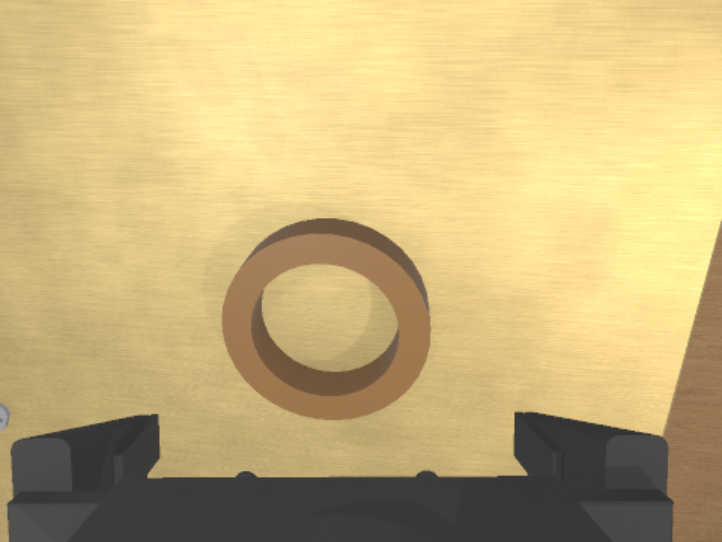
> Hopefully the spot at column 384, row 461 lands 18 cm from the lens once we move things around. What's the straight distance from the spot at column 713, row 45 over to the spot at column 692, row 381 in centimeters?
About 111.2 cm, straight-line.
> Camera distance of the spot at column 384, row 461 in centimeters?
Roughly 35.5 cm.
